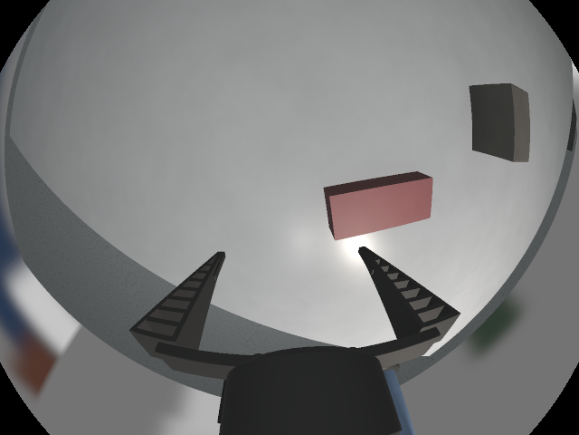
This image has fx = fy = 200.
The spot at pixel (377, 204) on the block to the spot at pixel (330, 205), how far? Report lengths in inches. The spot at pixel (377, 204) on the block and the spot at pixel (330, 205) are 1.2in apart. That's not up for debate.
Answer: 1.2in
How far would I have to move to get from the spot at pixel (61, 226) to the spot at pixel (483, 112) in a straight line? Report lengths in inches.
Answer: 87.2in
